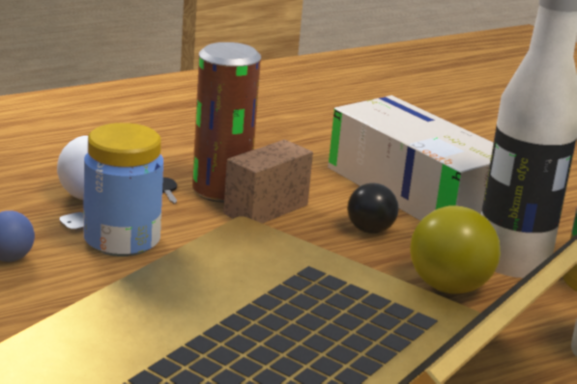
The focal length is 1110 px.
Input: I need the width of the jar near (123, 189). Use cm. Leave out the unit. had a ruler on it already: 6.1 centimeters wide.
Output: 6.1
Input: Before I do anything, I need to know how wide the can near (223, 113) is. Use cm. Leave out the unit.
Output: 5.1
